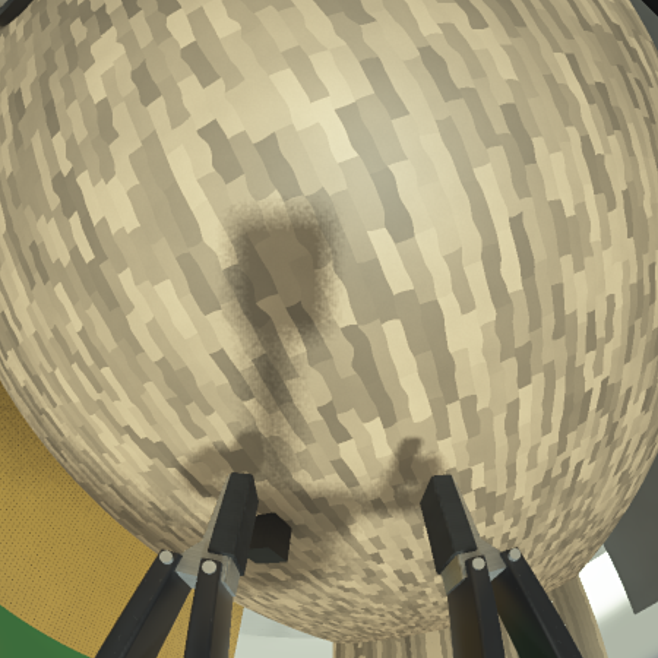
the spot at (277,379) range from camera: 5.2 in.
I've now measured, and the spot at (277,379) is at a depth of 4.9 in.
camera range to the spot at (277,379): 4.9 in.
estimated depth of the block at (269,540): 5.6 in.
